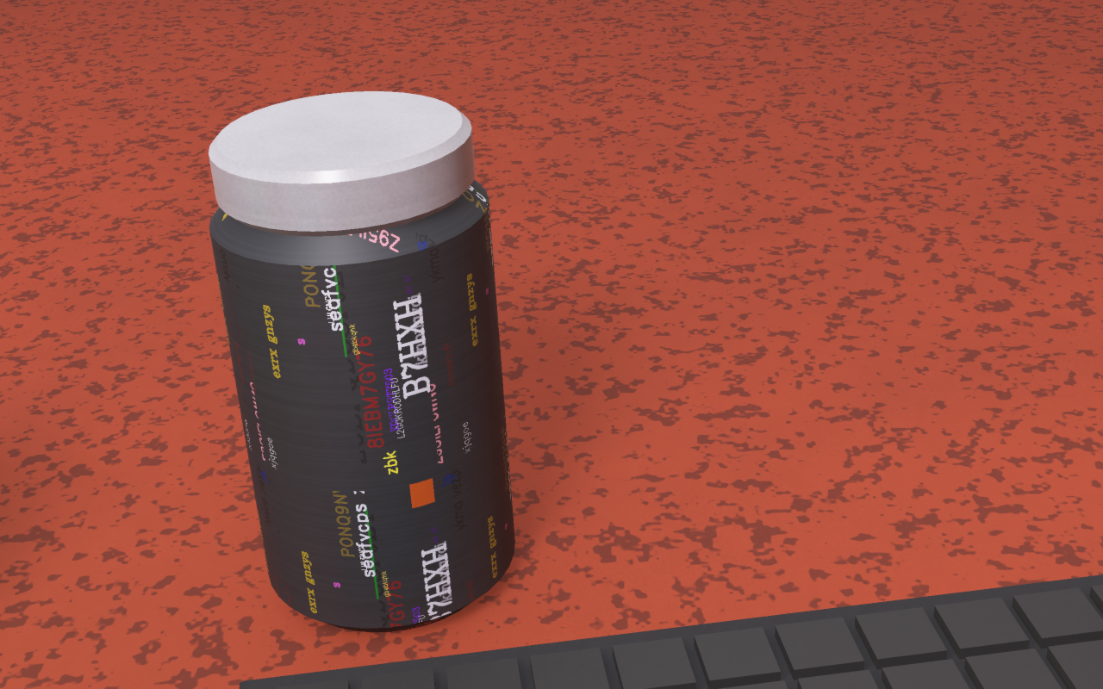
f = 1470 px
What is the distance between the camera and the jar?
32.9 cm
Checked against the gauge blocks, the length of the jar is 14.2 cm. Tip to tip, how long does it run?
14.2 cm
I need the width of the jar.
6.8 cm
